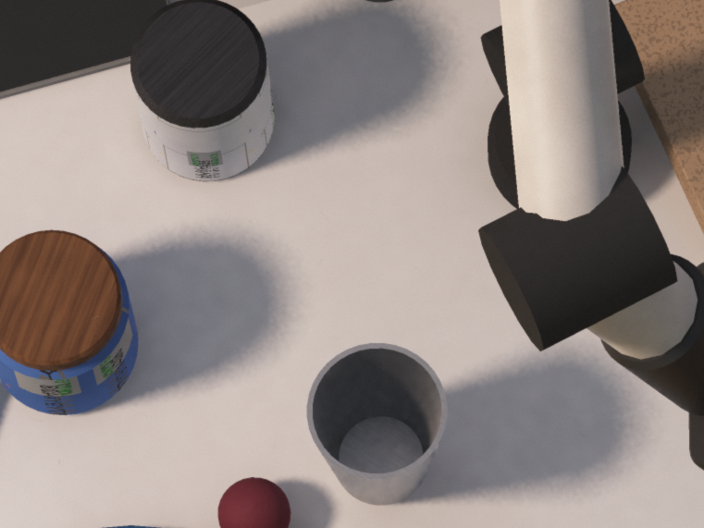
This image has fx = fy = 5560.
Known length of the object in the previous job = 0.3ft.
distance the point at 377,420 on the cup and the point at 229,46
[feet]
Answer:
Around 0.7ft, point to point.
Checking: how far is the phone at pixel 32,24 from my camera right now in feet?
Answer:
Close to 10.2ft.
